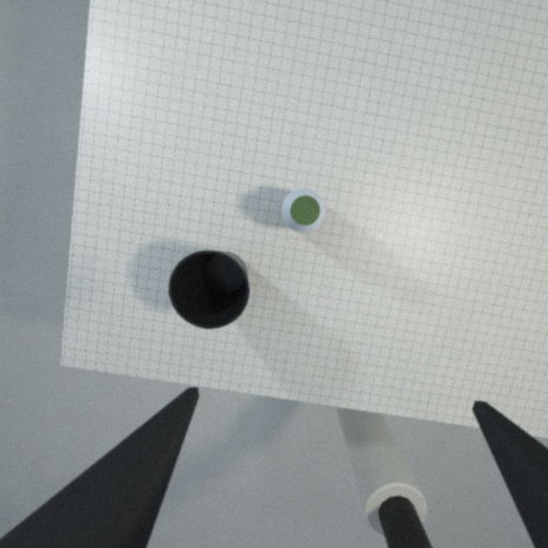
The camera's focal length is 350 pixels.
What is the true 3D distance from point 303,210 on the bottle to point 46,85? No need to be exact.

About 111 centimetres apart.

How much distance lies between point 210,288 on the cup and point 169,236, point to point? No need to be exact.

8 centimetres or so.

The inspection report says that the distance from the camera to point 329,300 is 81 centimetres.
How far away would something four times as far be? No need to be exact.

That would be 324 centimetres.

